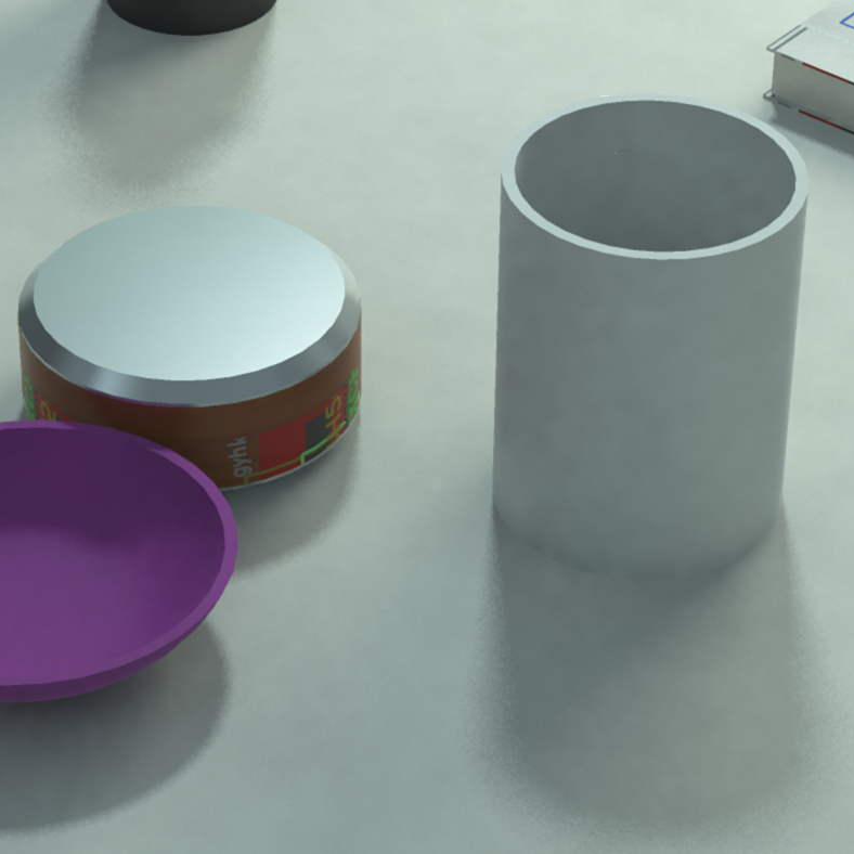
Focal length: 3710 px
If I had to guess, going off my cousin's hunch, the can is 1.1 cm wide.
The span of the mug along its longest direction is 11.6 cm.
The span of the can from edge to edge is 8.8 cm.
